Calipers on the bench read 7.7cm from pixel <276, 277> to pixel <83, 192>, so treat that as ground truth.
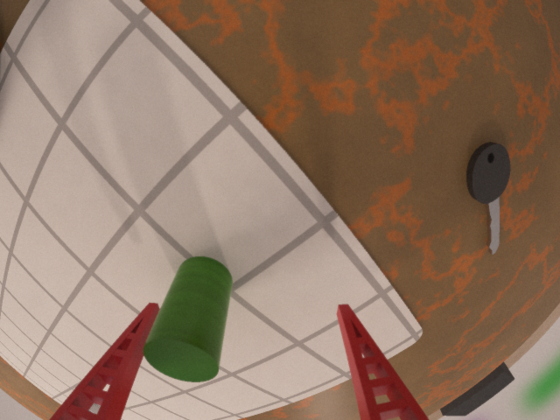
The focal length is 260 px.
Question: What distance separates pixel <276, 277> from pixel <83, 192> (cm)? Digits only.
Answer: 7.7

